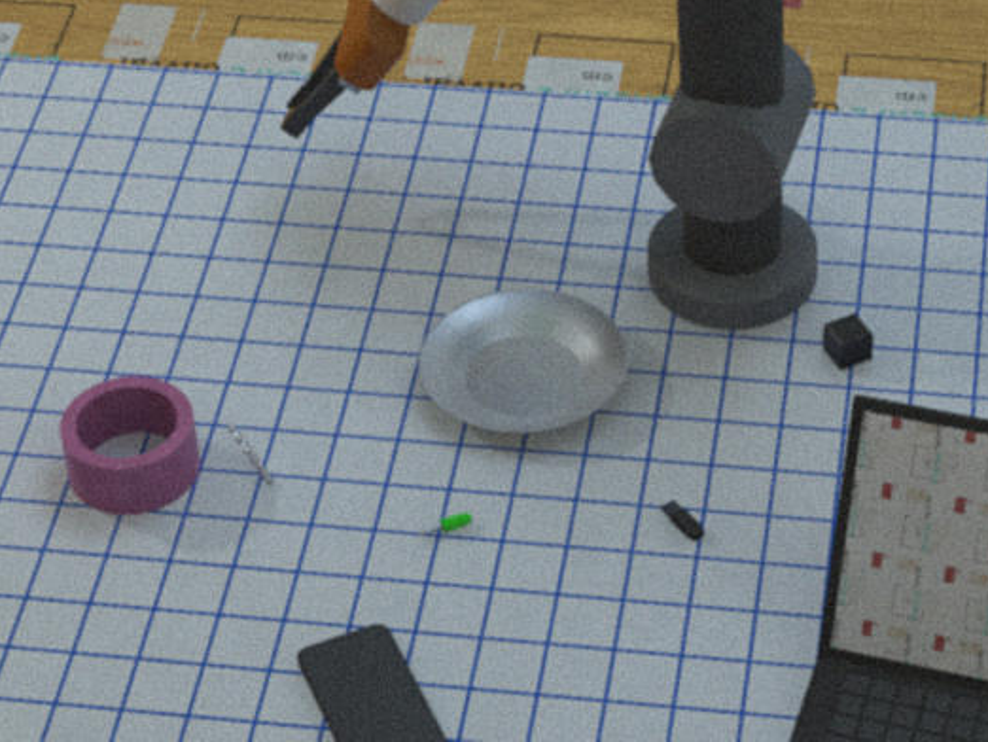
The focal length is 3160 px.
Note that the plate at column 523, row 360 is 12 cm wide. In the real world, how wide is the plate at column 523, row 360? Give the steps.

Physical size = 12.0 cm, as given
So the width is 12.0 cm.
